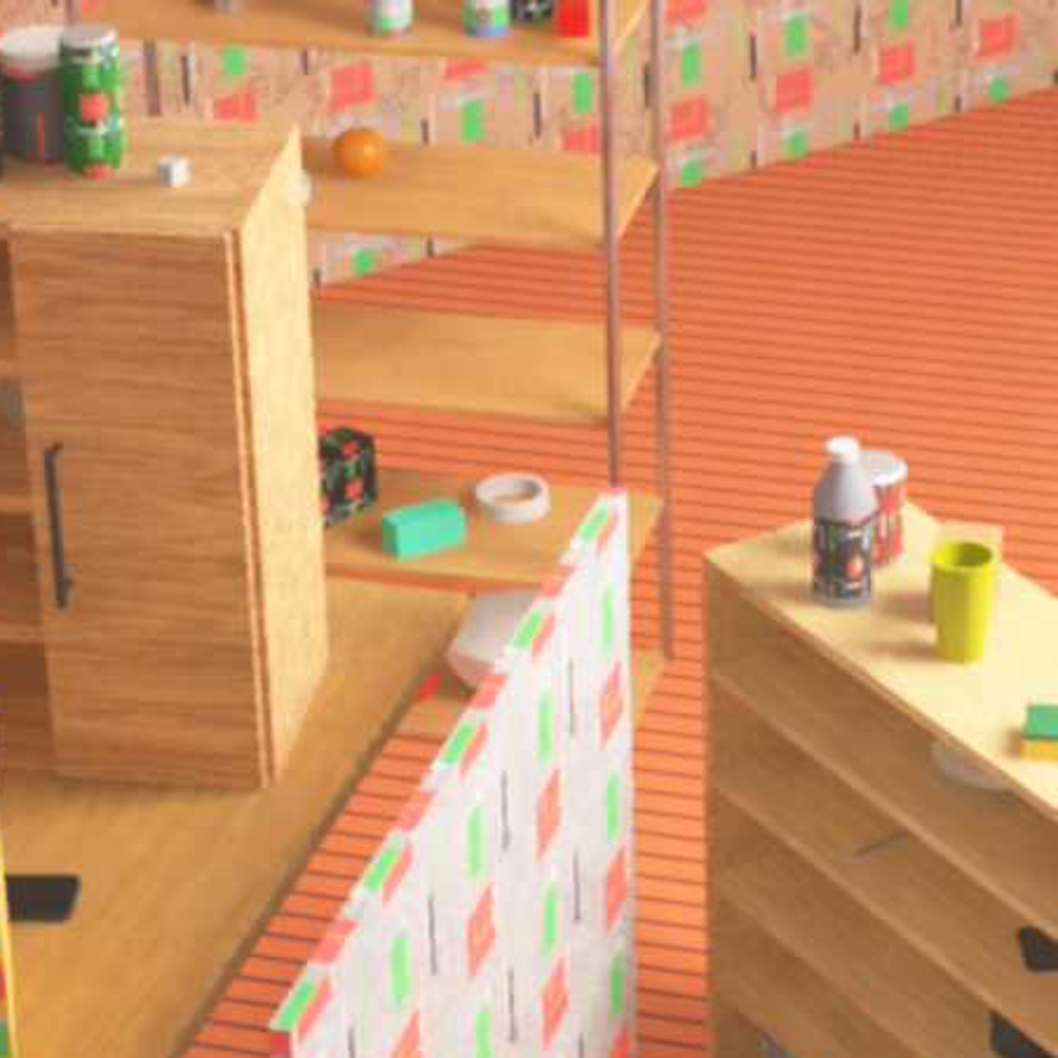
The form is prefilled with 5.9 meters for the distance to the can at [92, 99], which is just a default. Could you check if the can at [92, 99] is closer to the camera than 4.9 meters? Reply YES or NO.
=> YES
